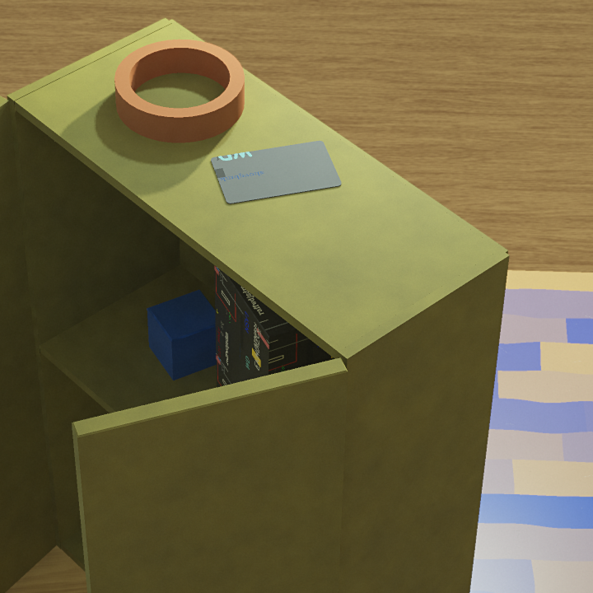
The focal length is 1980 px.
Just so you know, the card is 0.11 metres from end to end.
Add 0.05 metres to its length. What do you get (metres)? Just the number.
0.16
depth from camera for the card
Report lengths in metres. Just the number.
1.87
